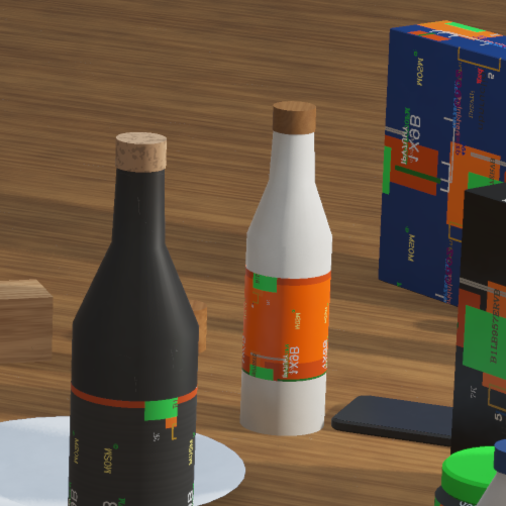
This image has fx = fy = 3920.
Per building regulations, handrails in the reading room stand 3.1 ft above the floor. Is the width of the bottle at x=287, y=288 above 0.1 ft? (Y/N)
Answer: Y
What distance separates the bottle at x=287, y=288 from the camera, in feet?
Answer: Depth: 8.9 ft.
